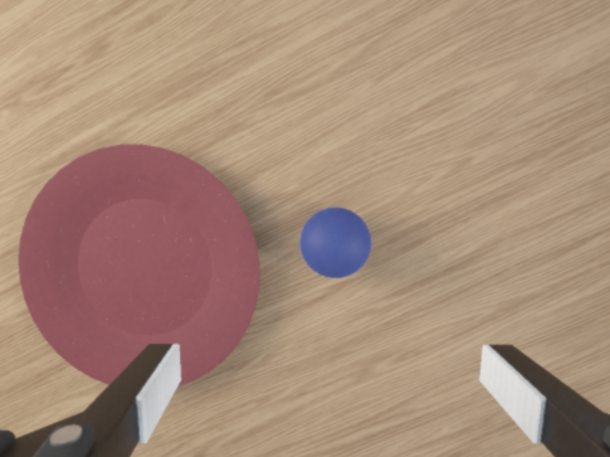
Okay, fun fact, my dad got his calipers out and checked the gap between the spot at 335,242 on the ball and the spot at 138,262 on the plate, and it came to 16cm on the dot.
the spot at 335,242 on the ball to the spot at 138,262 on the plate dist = 16cm
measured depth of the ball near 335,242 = 23.2cm
